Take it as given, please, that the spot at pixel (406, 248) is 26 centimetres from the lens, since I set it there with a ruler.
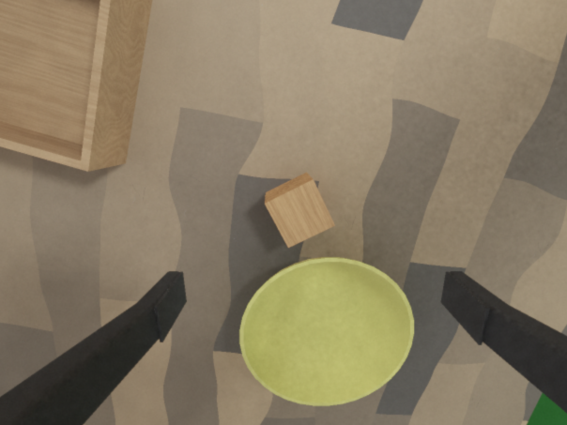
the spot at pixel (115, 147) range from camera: 20.7 centimetres
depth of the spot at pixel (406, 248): 26 centimetres
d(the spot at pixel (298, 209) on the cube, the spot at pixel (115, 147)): 14.2 centimetres
